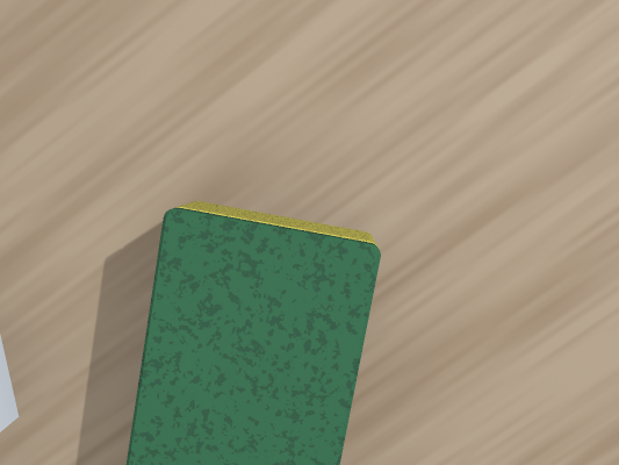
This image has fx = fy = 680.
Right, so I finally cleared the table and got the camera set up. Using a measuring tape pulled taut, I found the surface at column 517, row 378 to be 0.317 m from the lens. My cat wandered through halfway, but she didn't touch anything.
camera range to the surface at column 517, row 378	0.317 m
